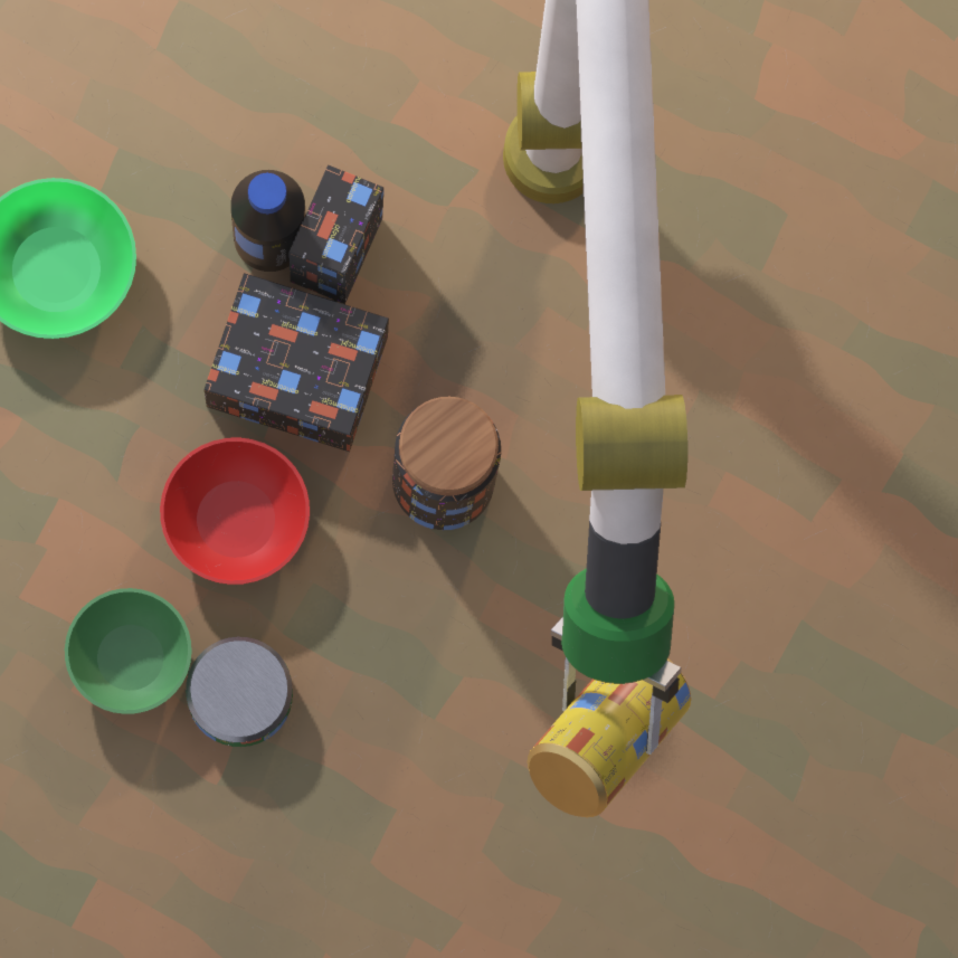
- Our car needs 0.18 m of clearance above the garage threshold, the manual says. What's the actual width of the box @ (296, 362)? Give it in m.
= 0.13
